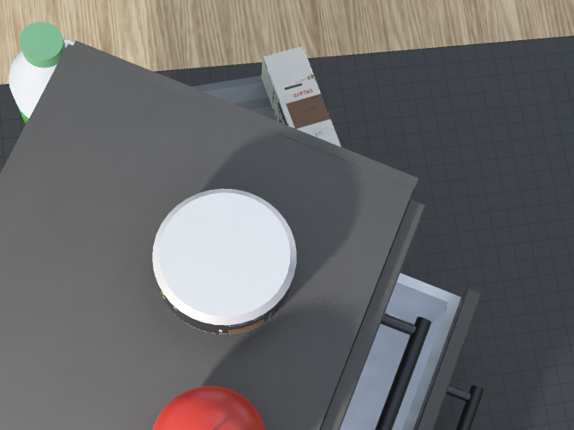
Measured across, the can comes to 3.3 inches.
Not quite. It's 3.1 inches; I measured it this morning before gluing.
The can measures 3.1 inches across.
